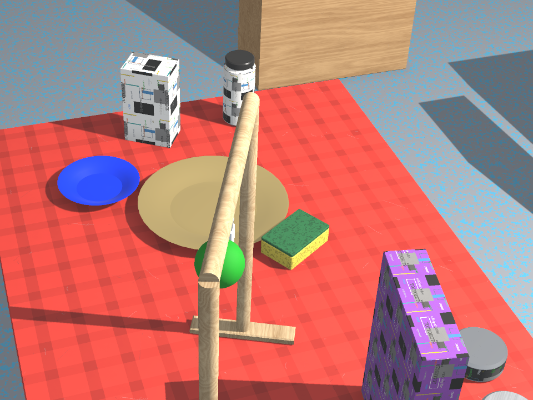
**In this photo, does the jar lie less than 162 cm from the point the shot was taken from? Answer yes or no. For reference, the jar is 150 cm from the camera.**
yes

